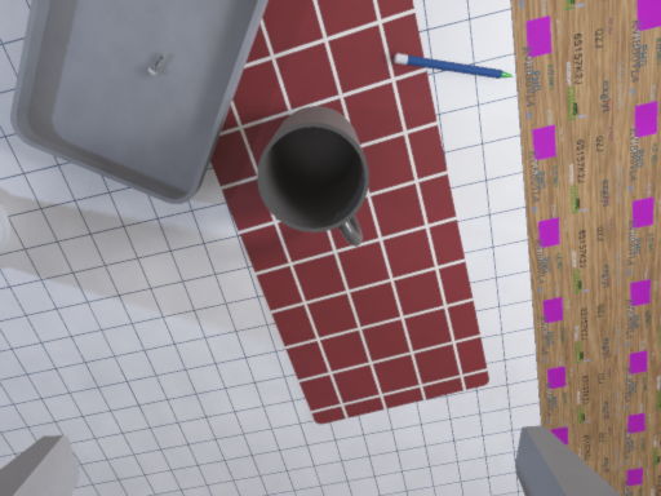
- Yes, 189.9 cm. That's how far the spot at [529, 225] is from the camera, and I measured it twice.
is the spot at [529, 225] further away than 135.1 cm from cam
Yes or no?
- yes
